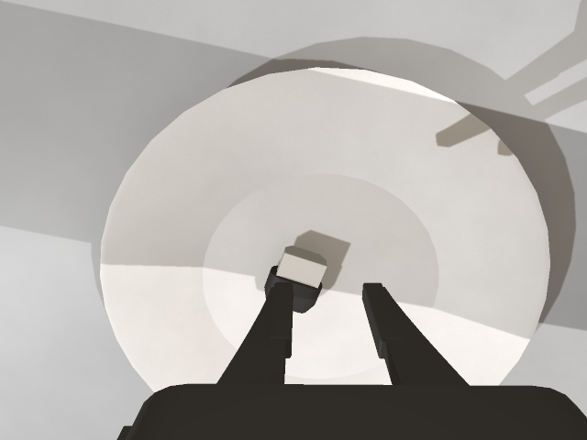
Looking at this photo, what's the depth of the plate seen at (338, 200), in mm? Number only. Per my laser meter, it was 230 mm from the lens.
230
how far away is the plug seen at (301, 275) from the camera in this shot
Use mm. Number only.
232
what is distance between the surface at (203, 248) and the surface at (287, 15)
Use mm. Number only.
145
